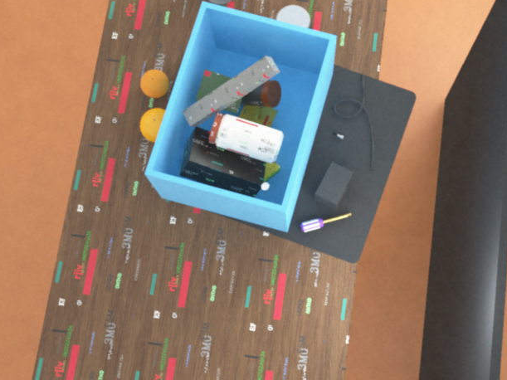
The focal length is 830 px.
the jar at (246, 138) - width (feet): 0.2
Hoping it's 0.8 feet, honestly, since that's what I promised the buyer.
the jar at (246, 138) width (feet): 0.2
